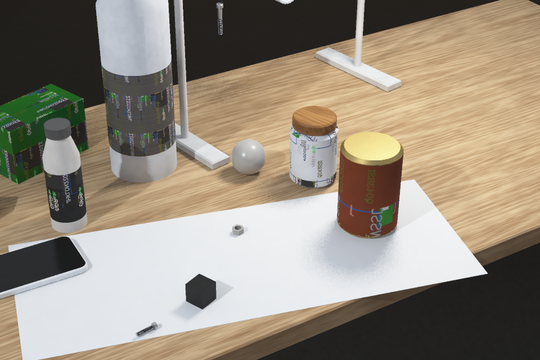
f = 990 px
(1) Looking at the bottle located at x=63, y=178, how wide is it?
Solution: 0.043 m
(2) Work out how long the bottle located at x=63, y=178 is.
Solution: 0.144 m
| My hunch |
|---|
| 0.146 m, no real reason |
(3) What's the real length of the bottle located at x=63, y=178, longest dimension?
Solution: 0.144 m
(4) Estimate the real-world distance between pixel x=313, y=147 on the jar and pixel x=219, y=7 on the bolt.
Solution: 0.233 m
